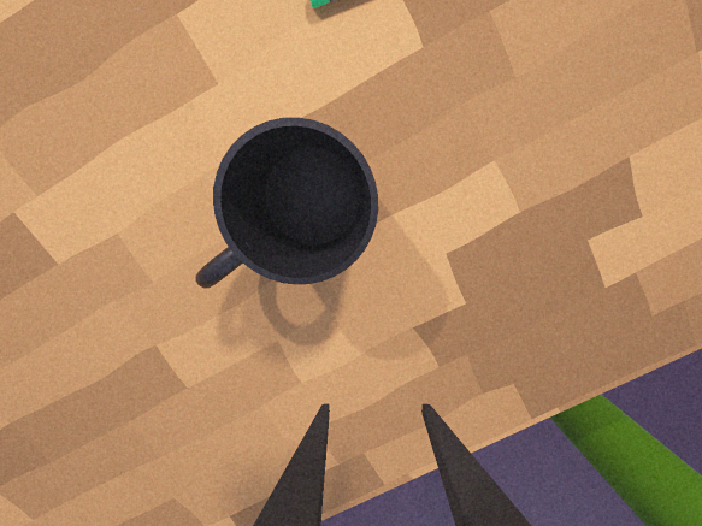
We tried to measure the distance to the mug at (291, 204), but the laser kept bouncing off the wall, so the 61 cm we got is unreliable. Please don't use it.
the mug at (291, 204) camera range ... 20 cm
